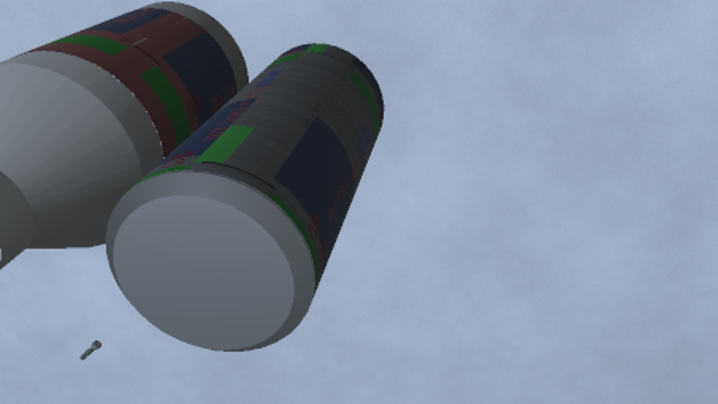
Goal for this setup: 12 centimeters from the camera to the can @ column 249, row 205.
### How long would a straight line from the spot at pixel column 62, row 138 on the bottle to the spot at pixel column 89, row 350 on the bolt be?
22.4 centimeters

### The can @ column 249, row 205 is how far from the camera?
14.5 centimeters

